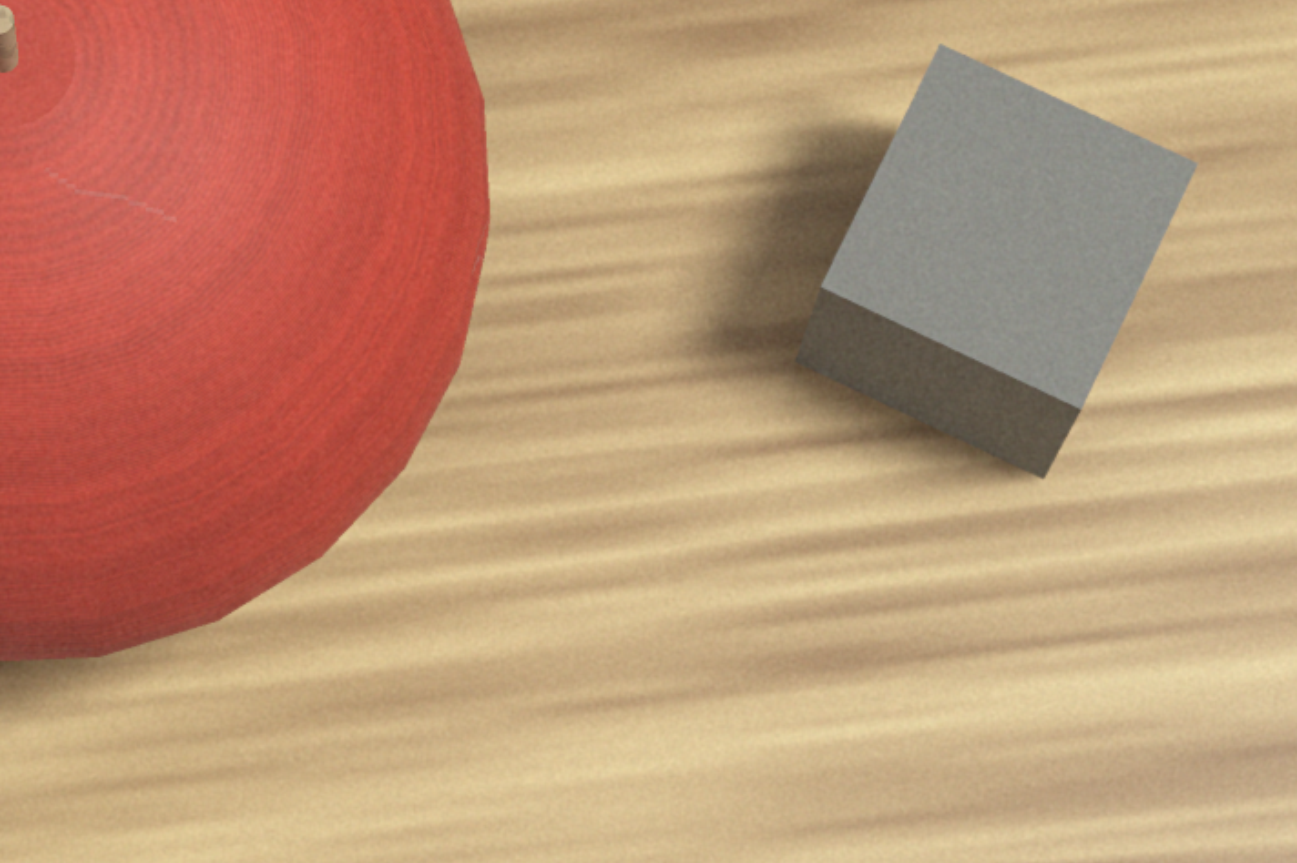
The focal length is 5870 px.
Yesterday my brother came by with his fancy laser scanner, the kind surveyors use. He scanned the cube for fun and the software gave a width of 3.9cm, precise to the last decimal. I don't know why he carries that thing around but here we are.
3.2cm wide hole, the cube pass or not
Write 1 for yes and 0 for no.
0

